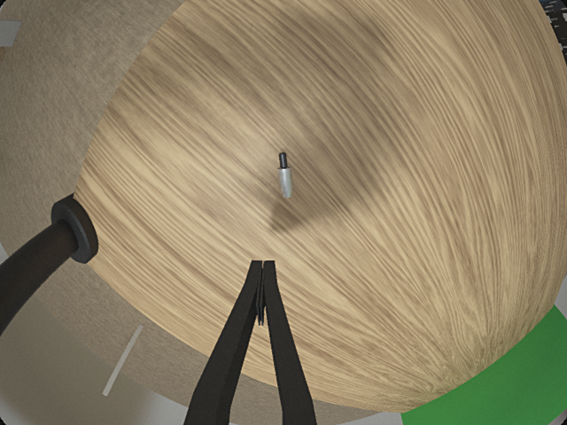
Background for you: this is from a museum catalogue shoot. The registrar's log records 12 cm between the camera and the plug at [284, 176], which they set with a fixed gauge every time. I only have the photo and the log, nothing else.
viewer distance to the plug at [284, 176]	12 cm.
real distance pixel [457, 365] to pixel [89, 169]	64.1 cm.
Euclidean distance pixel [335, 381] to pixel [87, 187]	38.2 cm.
